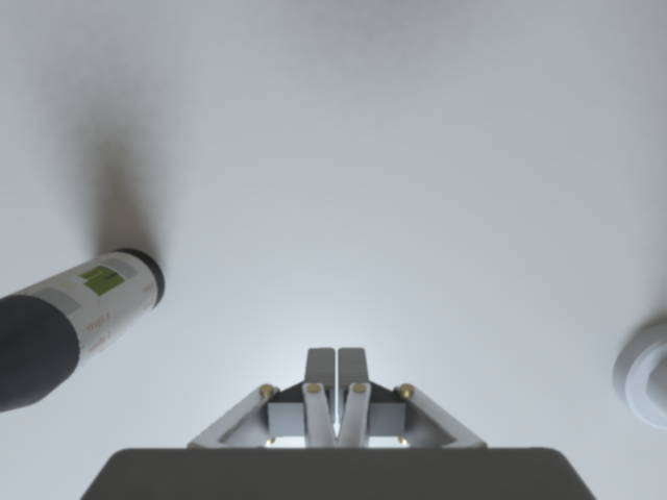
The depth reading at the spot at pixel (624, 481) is 37.5 cm.
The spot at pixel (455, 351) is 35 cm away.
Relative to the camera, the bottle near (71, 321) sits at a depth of 23.1 cm.
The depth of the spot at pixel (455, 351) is 35 cm.
